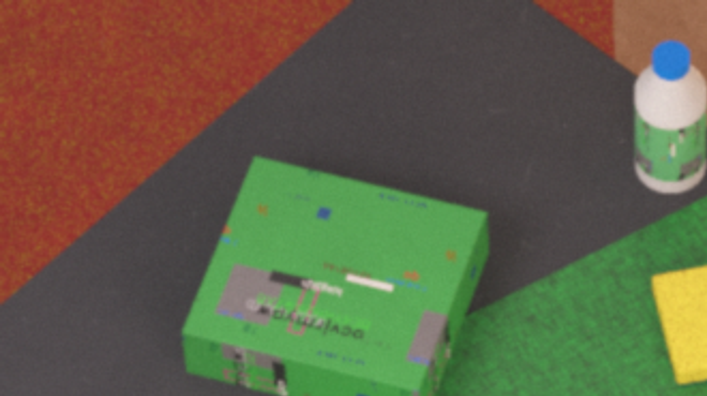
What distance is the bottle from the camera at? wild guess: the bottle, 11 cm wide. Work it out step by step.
True size ≈ 5.4 cm
Edges: (637, 116), (705, 116)
Apparent size = 705 − 637 = 68 px
Focal length ≈ 5460 px
Distance from the camera = focal length × true size / apparent size = 5460 × 5.4 / 68 = 433.6 cm
